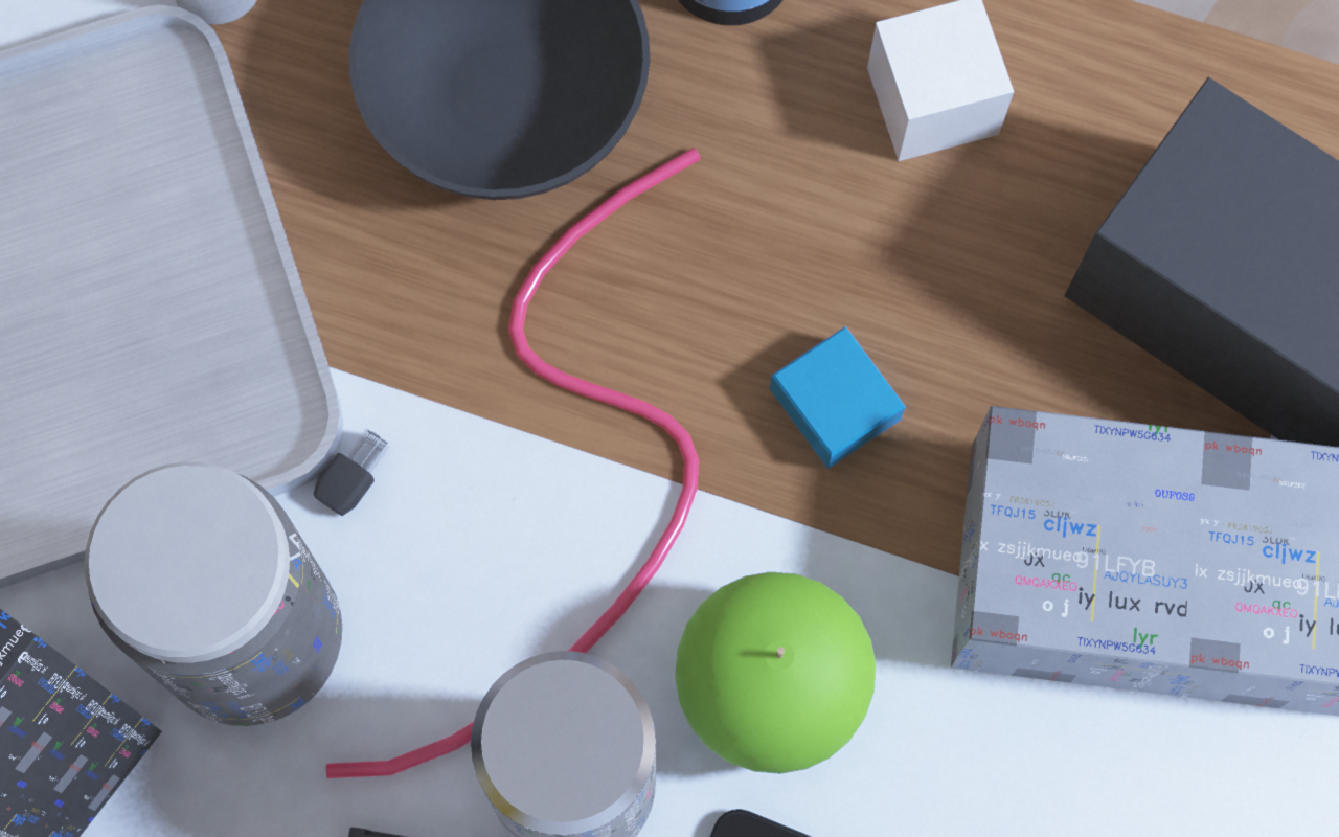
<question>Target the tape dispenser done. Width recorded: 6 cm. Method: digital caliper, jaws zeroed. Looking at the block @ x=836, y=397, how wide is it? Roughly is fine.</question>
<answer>Around 4 cm, I'd say.</answer>
